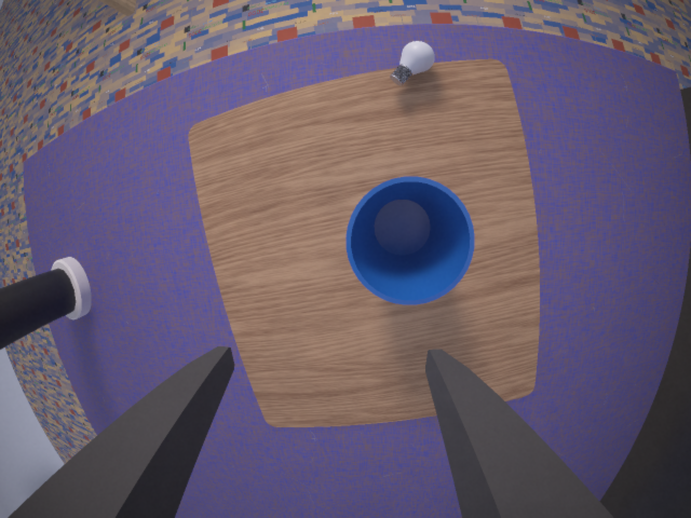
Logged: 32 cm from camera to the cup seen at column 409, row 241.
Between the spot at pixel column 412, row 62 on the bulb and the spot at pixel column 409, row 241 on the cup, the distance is 18.7 cm.
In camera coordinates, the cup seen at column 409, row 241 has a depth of 32 cm.
